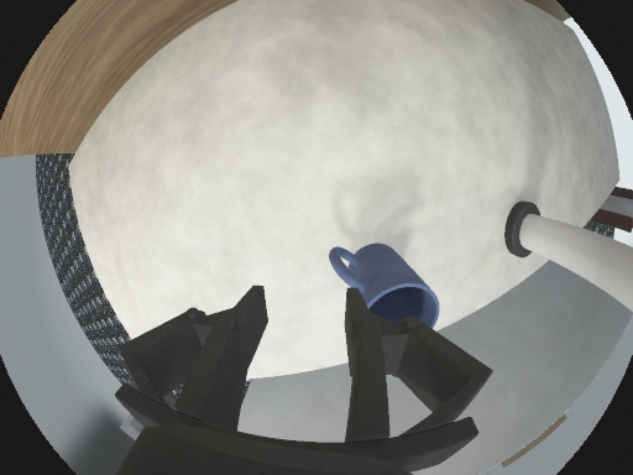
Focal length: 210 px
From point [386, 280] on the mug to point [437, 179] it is 16cm.
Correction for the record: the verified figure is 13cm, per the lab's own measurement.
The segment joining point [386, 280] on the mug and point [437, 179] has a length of 13cm.
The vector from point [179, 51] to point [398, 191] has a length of 33cm.
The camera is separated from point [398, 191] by 19cm.
